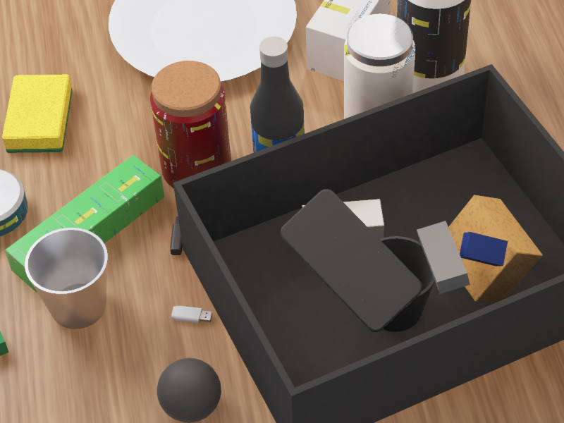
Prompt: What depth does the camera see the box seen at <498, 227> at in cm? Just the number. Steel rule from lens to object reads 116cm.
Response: 116

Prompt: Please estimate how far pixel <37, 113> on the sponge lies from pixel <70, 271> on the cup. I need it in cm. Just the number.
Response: 20

